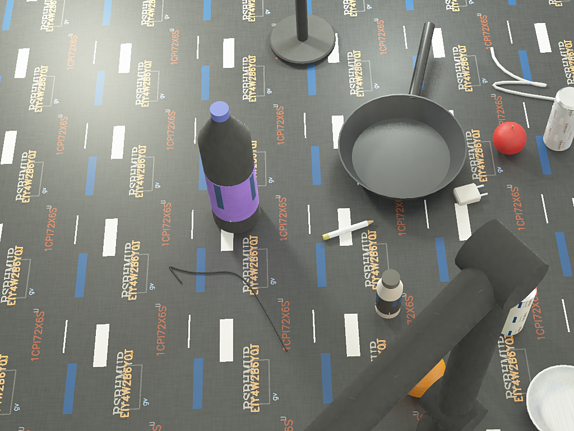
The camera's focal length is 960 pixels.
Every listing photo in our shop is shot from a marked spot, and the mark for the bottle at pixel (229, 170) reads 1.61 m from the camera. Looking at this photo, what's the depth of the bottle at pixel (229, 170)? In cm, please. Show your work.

Distance = 161.0 cm (given)
Answer: 161.0 cm
